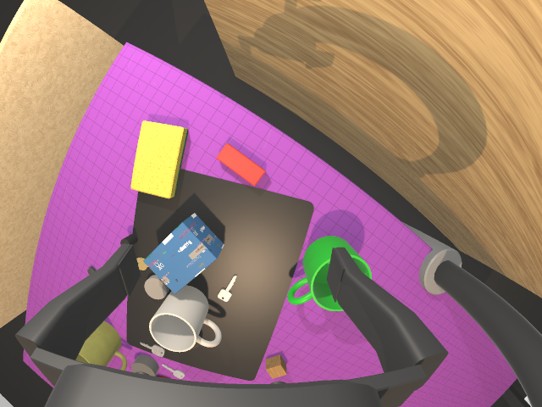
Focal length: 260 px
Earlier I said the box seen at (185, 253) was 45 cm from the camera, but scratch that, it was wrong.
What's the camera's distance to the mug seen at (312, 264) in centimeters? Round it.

Around 34 cm

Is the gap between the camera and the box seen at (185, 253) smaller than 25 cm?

No

